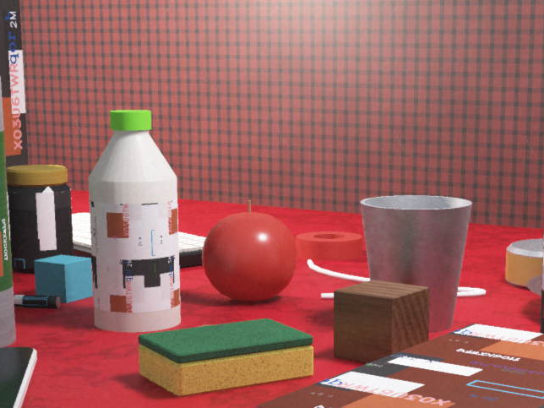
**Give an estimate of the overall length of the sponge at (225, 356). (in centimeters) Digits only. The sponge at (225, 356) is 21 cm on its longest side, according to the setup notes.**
21

